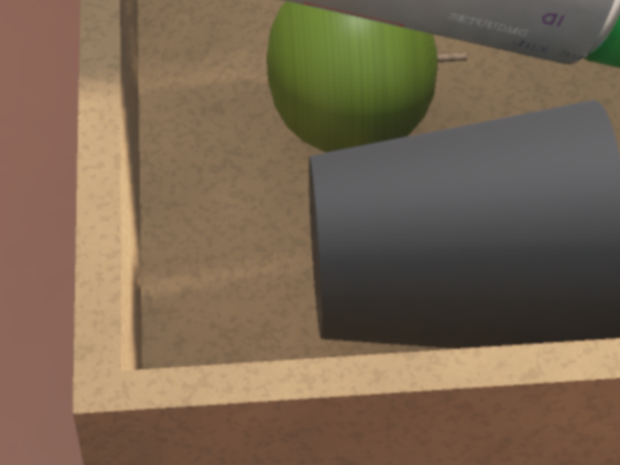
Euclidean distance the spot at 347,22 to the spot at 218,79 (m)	0.081
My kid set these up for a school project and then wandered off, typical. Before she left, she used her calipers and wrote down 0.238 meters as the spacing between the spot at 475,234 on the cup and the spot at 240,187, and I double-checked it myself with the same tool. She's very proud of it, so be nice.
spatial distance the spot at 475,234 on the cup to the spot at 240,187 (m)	0.238
